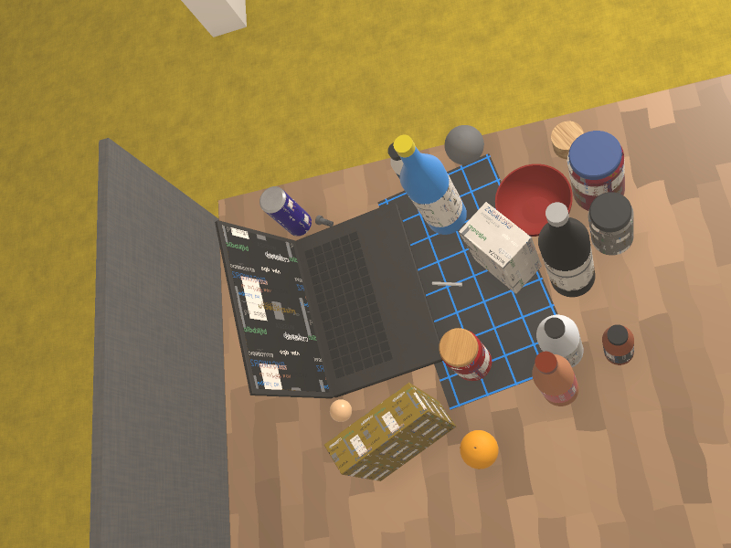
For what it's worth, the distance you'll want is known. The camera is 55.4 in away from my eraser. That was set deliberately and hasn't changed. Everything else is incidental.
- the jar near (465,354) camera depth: 47.7 in.
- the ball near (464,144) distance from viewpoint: 54.8 in.
